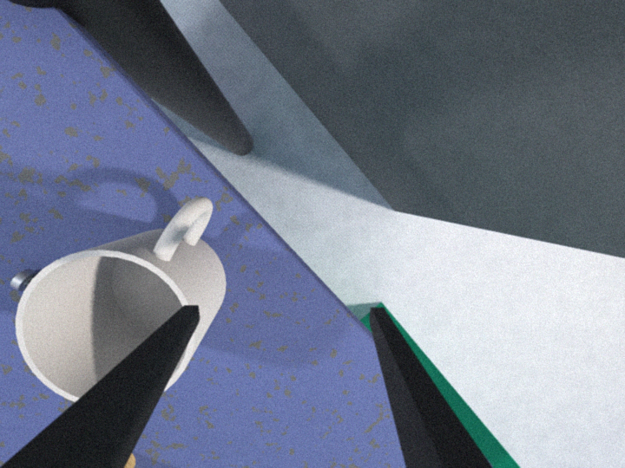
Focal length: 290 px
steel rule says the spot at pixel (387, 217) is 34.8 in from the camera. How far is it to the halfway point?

17.4 in

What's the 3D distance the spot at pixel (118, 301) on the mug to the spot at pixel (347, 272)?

30 in

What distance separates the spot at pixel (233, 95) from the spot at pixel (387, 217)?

21.9 in

